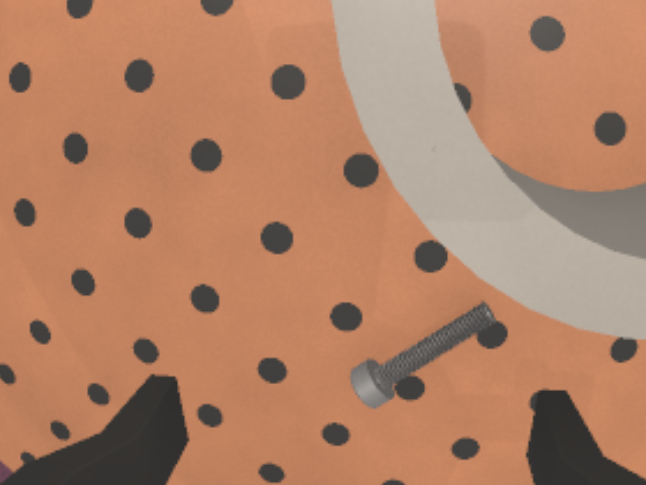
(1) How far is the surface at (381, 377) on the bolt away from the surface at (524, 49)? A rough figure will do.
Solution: about 3 inches
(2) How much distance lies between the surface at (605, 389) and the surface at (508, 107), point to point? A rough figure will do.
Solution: about 3 inches
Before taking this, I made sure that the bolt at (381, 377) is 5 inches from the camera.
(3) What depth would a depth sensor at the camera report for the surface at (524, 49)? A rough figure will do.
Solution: about 4 inches
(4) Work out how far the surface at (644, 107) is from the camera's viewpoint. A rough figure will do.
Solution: about 4 inches
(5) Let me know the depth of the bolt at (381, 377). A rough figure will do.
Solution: 5 inches
